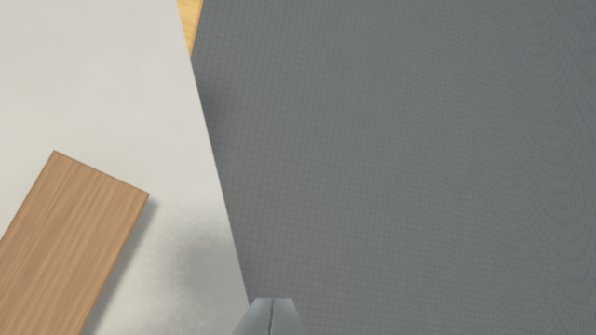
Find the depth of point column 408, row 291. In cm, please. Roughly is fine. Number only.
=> 119
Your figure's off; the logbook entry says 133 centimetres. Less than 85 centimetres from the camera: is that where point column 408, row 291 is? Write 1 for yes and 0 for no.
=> 0
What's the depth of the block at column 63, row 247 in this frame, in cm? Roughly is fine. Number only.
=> 22
